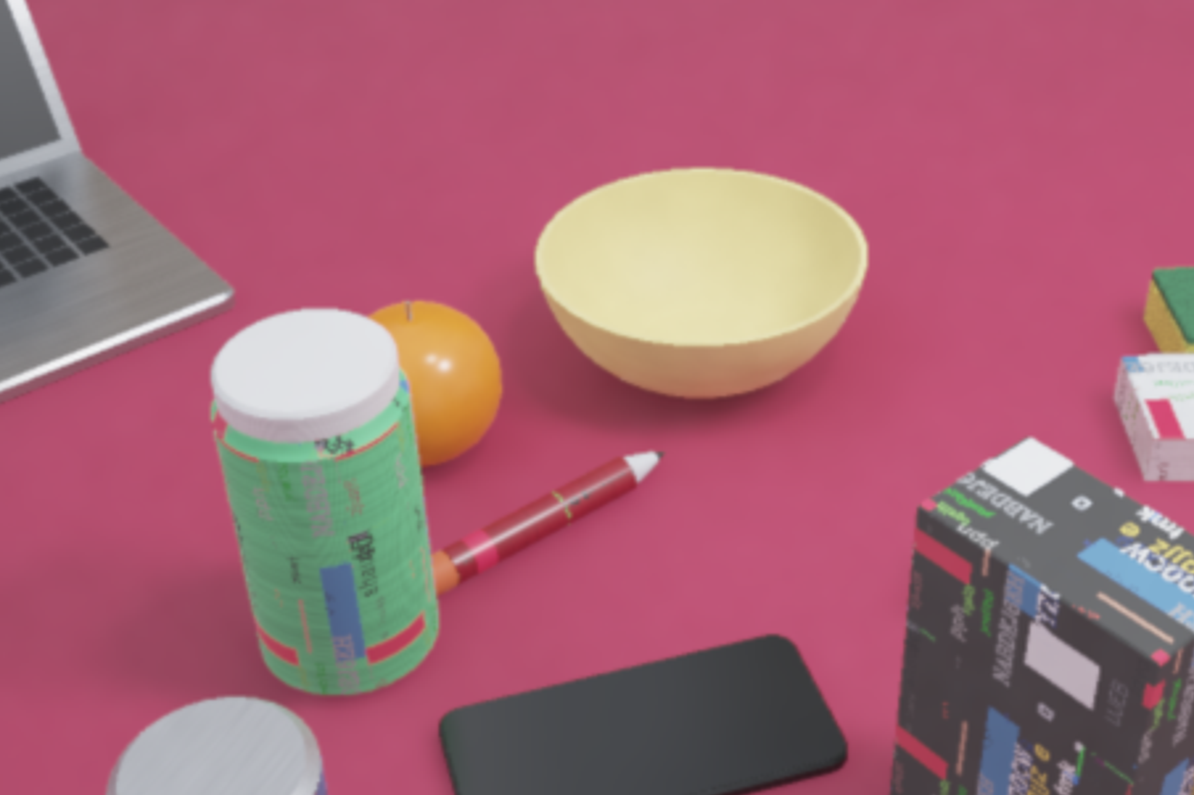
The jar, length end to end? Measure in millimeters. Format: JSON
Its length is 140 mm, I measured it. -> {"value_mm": 140}
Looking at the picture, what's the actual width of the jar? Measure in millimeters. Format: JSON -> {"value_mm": 65}
